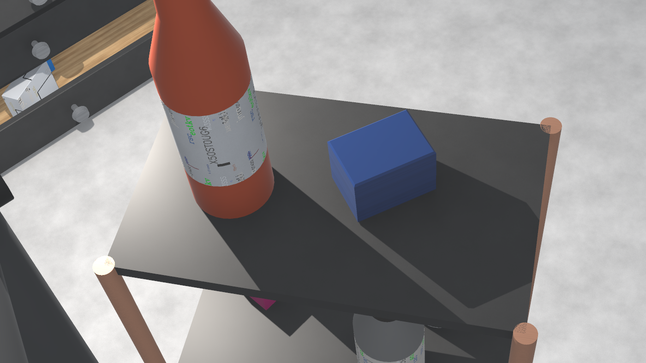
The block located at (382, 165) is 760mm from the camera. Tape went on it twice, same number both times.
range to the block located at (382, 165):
760mm
